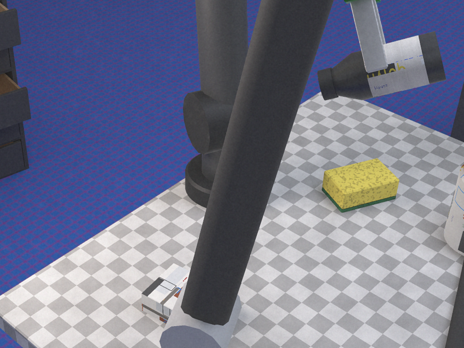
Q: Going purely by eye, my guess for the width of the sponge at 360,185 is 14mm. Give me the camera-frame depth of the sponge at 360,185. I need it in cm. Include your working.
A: Actual size ≈ 6.7 cm
Opposite edges: (355, 163), (366, 206)
Apparent size = √((366 - 355)² + (206 - 163)²) = 44 px
Focal length ≈ 800 px
Distance from the camera = focal length · actual size / apparent size = 800 · 6.7 / 44 = 121.8 cm
